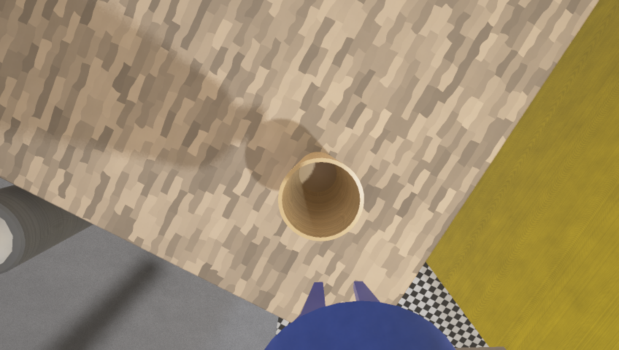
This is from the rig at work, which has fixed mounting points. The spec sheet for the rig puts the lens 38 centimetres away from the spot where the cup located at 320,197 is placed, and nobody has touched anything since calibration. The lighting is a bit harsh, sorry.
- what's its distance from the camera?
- The cup located at 320,197 sits 38 centimetres from the camera.
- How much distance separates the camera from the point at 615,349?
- In camera coordinates, the point at 615,349 has a depth of 52.7 centimetres.
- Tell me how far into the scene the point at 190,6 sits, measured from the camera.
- Along the camera's viewing axis, the point at 190,6 is 36.6 centimetres out.
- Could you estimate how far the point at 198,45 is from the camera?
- Along the camera's viewing axis, the point at 198,45 is 37.3 centimetres out.
